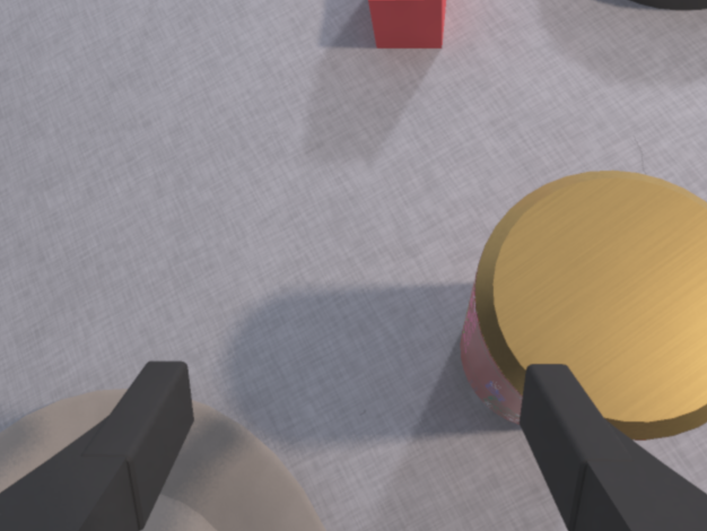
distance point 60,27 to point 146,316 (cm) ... 20.5
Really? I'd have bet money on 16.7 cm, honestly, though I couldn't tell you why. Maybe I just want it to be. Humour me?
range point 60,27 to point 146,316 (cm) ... 20.5
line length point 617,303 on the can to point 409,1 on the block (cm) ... 19.7
